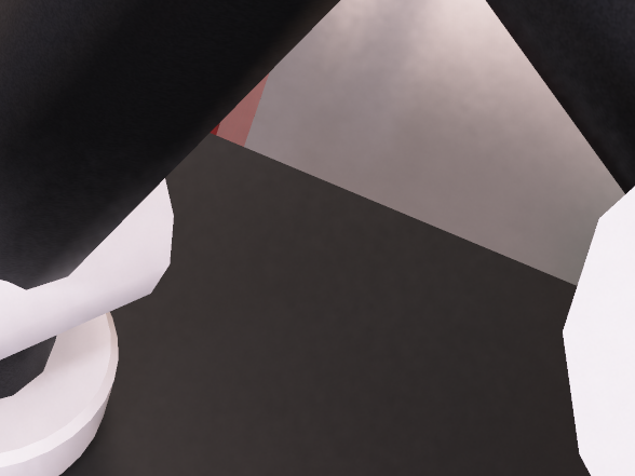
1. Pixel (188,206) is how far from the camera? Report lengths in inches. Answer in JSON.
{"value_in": 25.7}
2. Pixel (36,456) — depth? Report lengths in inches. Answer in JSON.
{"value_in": 18.8}
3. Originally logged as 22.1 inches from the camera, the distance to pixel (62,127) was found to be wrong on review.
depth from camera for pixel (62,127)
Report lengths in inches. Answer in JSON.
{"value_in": 13.1}
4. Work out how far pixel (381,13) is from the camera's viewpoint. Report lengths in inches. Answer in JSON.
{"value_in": 86.3}
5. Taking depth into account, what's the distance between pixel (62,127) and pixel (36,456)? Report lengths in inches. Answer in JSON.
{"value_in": 7.6}
